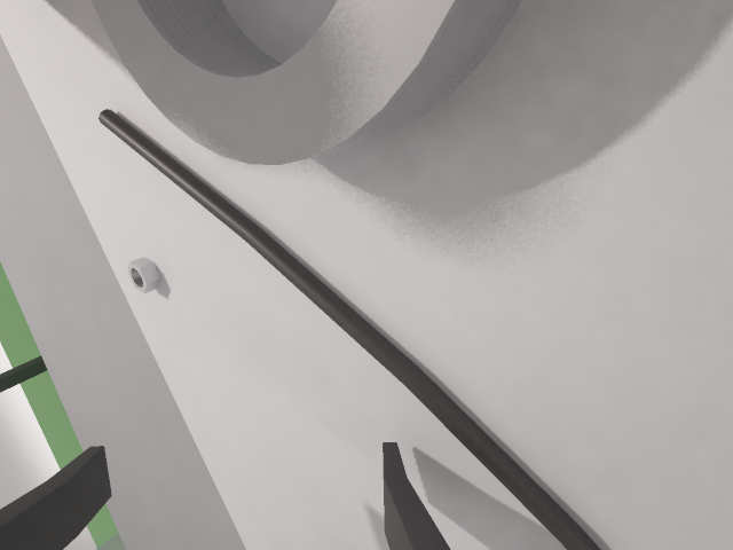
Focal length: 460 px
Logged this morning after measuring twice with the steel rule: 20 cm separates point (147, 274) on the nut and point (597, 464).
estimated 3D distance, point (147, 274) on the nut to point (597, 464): 20 cm
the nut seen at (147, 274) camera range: 22.3 cm
